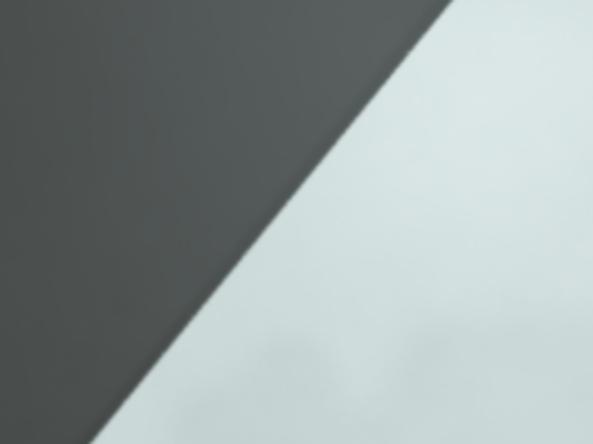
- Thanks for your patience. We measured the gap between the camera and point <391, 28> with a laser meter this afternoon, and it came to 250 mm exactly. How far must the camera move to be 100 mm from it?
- 150 mm
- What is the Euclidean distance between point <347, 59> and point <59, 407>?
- 102 mm
